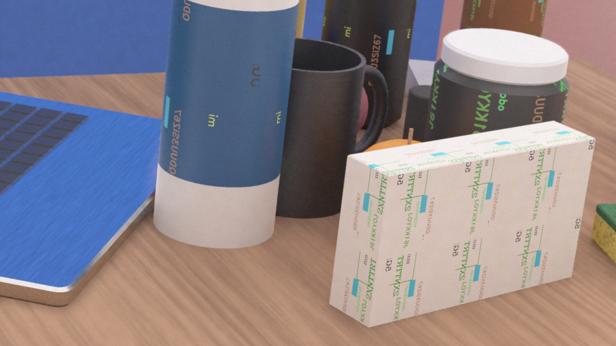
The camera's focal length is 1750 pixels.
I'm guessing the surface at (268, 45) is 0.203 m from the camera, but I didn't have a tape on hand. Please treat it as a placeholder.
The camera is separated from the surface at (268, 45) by 1.029 m.
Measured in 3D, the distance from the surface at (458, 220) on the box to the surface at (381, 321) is 0.073 m.
